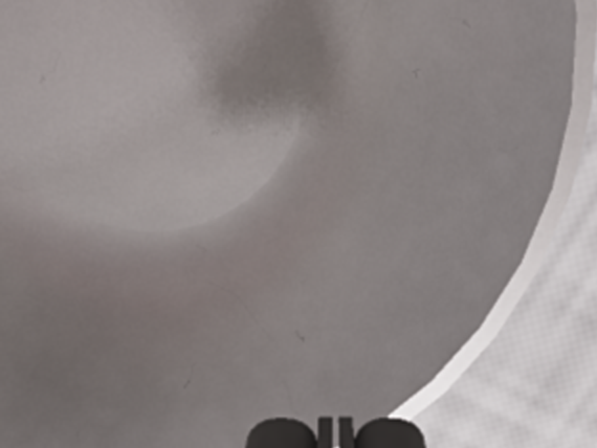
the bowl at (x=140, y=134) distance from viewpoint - 15.7 centimetres
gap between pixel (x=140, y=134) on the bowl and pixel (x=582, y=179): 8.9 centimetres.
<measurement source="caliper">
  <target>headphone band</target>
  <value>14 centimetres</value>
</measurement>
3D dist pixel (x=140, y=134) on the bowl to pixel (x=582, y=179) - 8.9 centimetres
